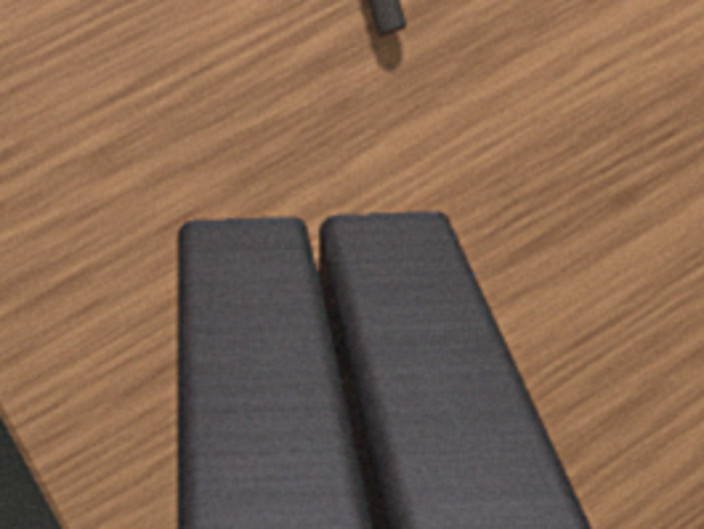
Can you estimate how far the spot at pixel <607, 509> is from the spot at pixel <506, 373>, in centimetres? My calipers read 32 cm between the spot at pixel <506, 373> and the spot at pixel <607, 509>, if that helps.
32
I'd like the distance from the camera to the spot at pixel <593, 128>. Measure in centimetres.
37.4
